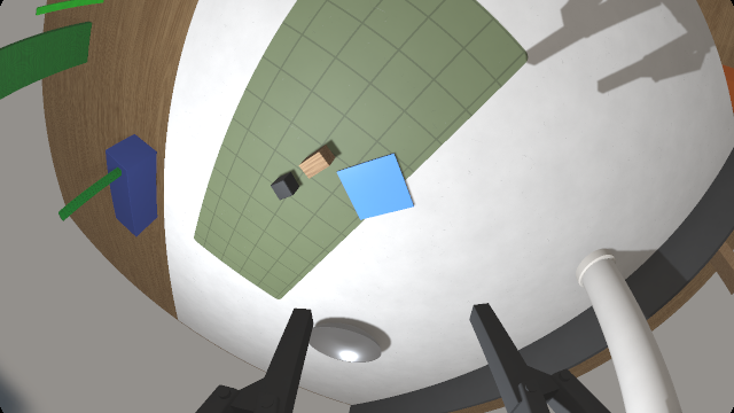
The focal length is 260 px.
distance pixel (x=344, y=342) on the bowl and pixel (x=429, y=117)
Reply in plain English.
58.3 centimetres or so.

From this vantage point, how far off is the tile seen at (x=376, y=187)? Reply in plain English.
35.2 centimetres, roughly.

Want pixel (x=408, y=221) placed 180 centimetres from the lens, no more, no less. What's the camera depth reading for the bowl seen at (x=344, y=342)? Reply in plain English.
The bowl seen at (x=344, y=342) sits about 61.9 centimetres away.

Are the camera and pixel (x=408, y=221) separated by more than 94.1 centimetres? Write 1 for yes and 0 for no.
0

